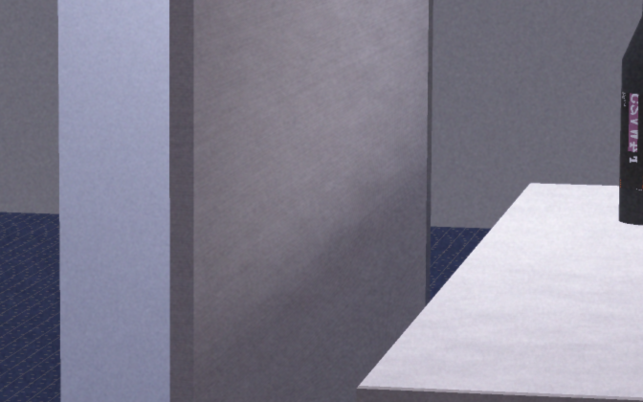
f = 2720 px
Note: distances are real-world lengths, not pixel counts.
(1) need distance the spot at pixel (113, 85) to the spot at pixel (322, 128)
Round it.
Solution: 1.3 m
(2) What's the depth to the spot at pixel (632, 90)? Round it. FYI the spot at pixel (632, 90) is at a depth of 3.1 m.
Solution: 3.1 m
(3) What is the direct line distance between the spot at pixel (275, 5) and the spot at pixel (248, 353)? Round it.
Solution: 0.3 m
